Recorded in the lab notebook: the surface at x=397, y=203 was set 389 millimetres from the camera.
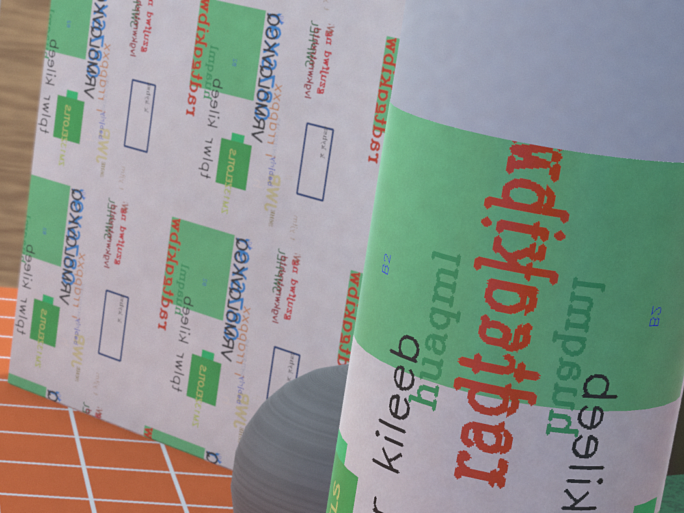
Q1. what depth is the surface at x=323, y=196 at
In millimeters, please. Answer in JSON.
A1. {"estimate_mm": 567}

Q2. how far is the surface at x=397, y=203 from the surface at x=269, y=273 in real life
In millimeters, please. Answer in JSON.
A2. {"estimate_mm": 196}

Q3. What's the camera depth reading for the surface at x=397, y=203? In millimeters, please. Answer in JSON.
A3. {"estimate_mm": 389}

